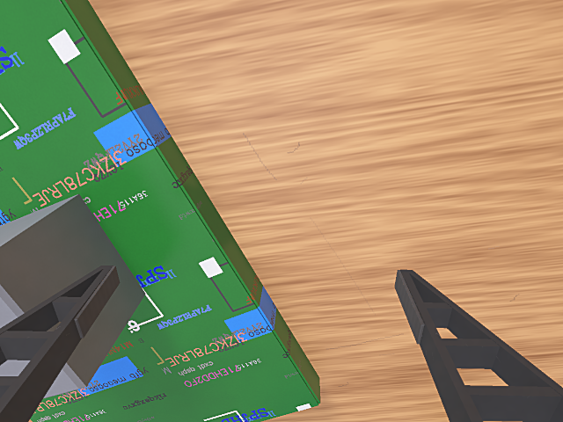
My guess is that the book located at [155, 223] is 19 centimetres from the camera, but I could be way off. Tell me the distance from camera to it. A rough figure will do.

Roughly 15 centimetres from the viewpoint.

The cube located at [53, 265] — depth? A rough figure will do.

Around 12 centimetres.

